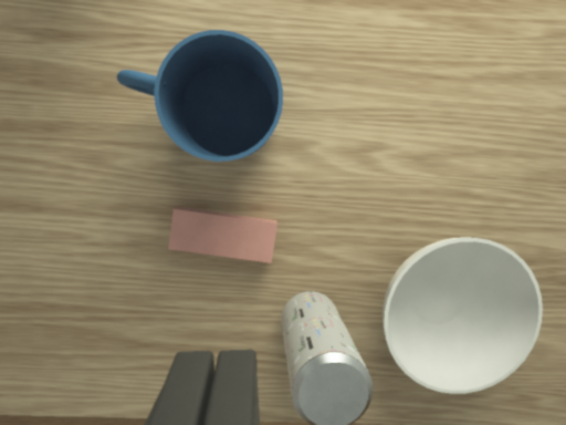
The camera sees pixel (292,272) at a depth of 40.1 cm.
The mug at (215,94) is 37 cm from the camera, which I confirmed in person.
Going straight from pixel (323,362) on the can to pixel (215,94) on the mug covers 23.4 cm.
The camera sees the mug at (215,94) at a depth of 37 cm.
